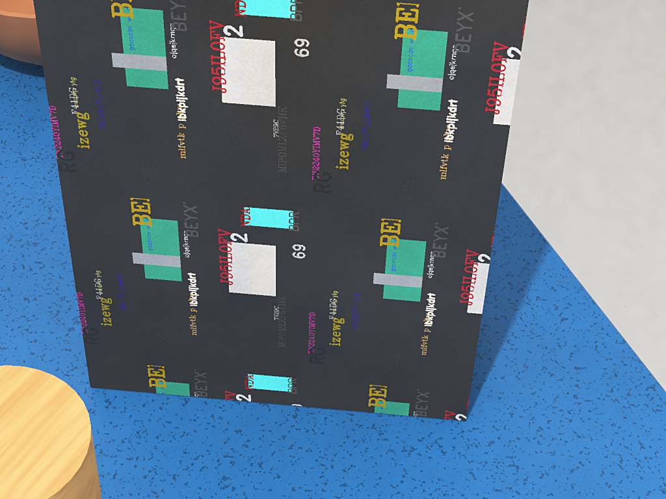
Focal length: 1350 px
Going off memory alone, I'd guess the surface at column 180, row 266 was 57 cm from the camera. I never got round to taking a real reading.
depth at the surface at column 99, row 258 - 46.7 cm
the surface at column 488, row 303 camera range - 55.5 cm
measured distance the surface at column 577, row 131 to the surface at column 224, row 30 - 167.3 cm
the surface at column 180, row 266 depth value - 46.6 cm
